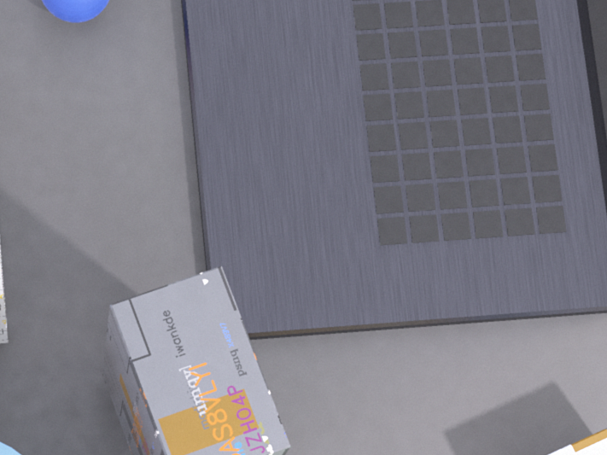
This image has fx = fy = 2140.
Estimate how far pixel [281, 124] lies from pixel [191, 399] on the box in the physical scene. The straight-line distance between pixel [191, 399] on the box and pixel [281, 124] is 10.4 inches.
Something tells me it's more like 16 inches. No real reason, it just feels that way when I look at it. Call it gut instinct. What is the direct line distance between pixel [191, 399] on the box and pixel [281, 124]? Between pixel [191, 399] on the box and pixel [281, 124], the distance is 10.4 inches.
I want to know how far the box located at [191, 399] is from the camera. Measured from the camera, the box located at [191, 399] is 41.1 inches away.
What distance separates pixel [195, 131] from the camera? Seen from the camera, pixel [195, 131] lies at a depth of 49.4 inches.
